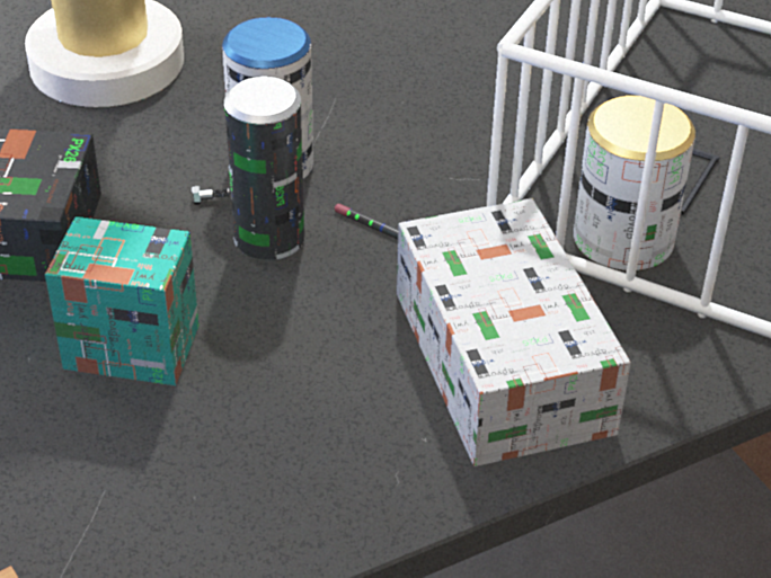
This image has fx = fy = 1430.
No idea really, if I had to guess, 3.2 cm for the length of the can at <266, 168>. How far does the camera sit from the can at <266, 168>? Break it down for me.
Real span ~ 13.9 cm
Edge pixels: (261, 77), (270, 261)
Span in pixels = sqrt((270 - 261)**2 + (261 - 77)**2) = 184 px
Distance = focal length * real span / span in pixels = 1430 * 13.9 / 184 = 108.0 cm
